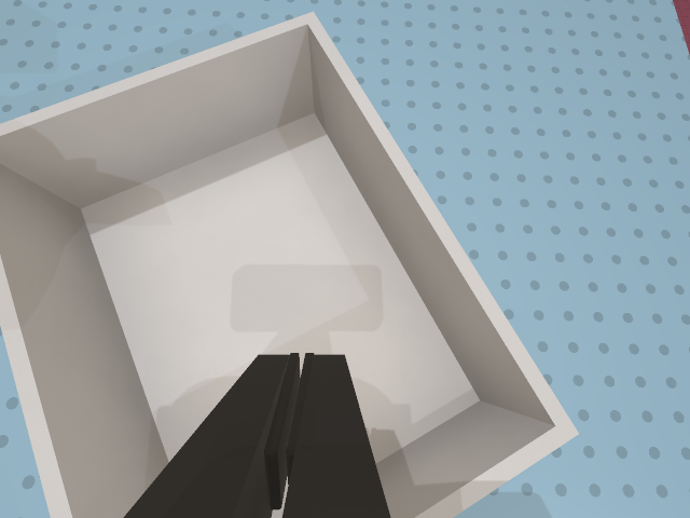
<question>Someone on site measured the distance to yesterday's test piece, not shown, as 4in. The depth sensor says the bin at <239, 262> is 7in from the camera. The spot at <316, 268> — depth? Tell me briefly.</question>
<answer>7in from the camera.</answer>
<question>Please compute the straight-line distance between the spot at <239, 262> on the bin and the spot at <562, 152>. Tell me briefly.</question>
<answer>Straight line: 8in.</answer>
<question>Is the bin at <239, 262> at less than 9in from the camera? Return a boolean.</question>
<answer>true</answer>
